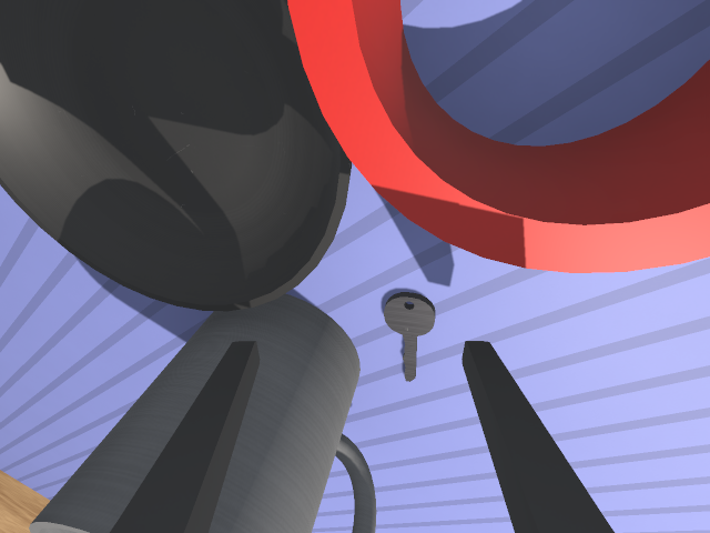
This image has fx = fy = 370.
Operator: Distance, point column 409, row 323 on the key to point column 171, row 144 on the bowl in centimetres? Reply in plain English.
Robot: The distance is about 11 cm.
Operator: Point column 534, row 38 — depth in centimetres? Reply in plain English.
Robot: Its depth is about 9 cm.
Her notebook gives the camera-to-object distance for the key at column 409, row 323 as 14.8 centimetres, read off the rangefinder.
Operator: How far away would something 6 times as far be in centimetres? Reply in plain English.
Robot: Going by the figure you gave, it's 88.8 cm.
